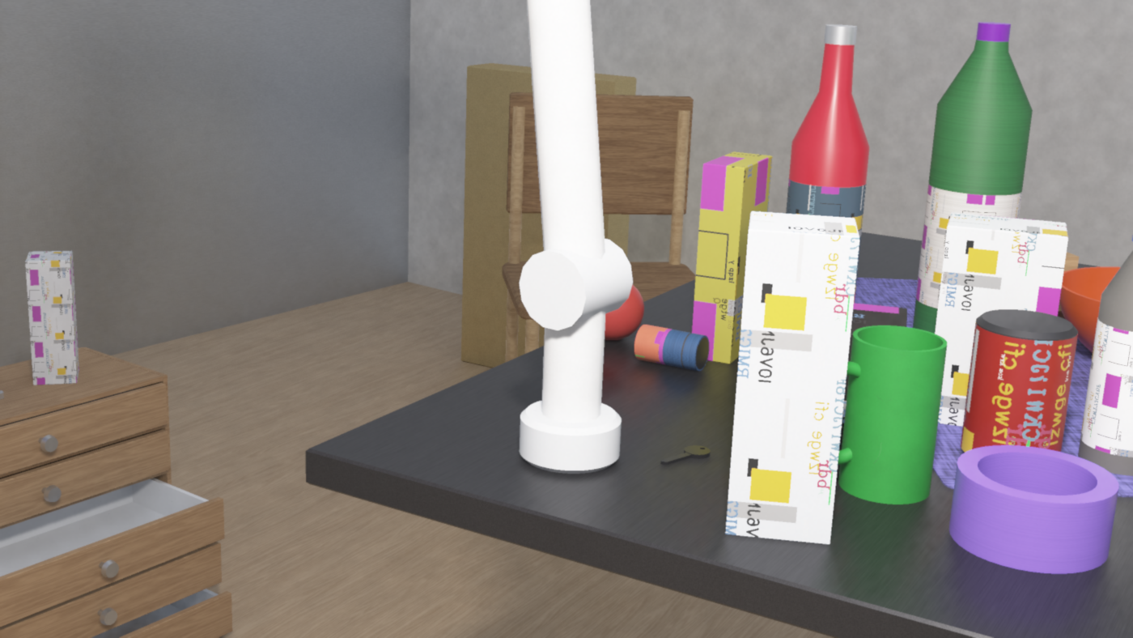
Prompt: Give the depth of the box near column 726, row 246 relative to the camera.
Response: 127.1 cm

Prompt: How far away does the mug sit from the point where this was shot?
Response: 97.3 cm

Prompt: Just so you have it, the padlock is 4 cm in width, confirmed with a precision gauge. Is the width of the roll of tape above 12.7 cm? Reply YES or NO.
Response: NO

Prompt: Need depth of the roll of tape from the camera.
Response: 88.3 cm

